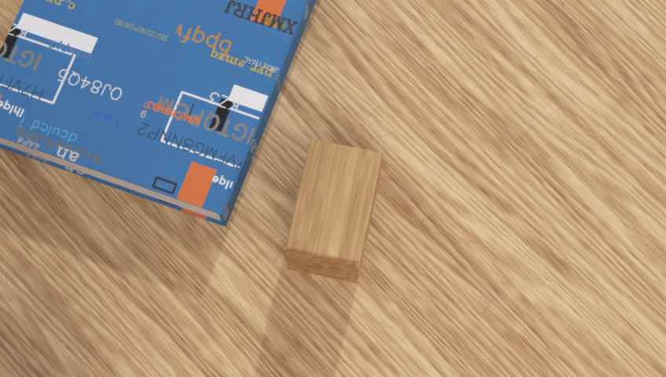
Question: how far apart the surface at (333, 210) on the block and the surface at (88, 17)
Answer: Around 18.1 cm

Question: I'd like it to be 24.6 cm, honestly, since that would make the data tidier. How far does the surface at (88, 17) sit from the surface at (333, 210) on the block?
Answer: Around 18.1 cm

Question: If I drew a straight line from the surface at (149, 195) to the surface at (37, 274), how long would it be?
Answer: Around 7.4 cm

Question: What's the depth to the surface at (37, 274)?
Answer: Around 69.2 cm

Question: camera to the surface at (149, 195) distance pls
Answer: Around 70.2 cm

